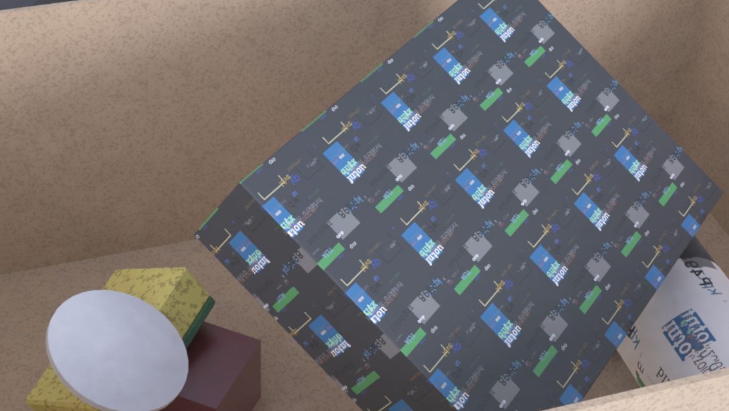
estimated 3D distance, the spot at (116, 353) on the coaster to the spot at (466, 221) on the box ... 22 cm
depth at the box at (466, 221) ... 73.8 cm
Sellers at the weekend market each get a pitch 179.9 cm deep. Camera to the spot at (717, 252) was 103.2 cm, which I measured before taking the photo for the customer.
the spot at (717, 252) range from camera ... 103.2 cm
